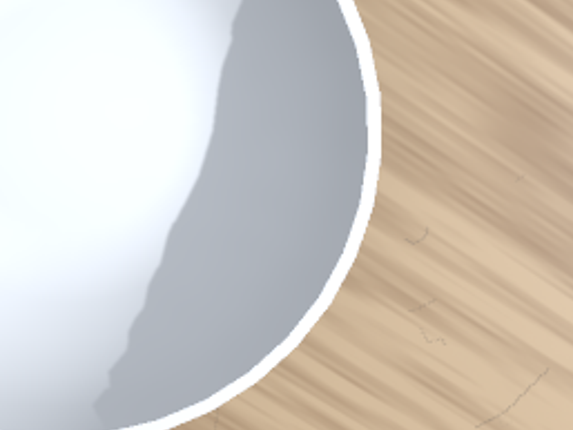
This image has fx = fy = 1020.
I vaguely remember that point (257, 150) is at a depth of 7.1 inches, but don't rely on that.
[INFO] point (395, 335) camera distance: 10.8 inches
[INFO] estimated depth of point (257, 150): 9.7 inches
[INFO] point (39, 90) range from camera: 9.4 inches
